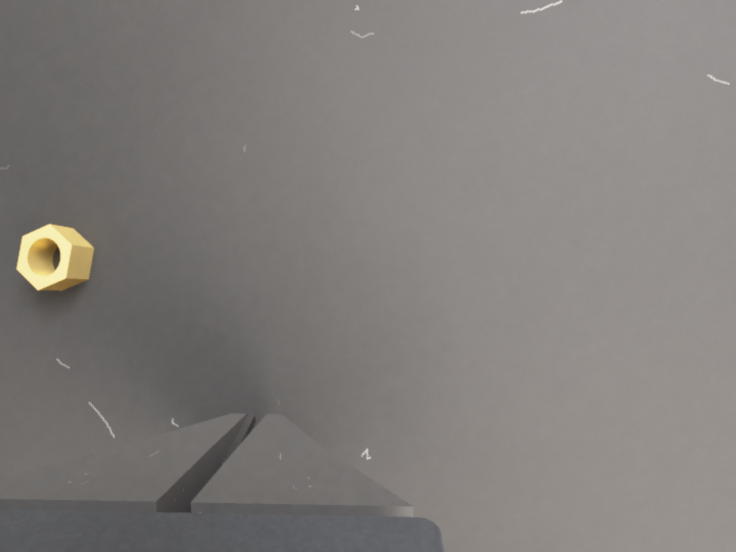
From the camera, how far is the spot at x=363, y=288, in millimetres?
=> 123
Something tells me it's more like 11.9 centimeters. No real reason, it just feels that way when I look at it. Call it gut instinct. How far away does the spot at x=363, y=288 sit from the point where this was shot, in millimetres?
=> 123
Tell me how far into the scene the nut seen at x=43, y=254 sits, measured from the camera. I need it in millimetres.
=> 136
